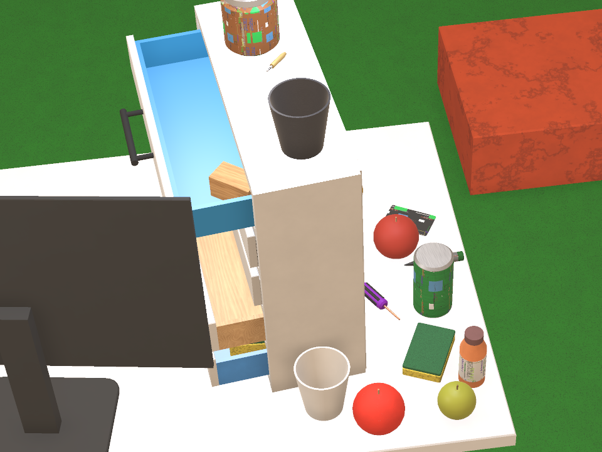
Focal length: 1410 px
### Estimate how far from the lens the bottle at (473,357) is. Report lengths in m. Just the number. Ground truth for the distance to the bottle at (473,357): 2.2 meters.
2.2

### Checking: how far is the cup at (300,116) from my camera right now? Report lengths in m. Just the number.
1.94

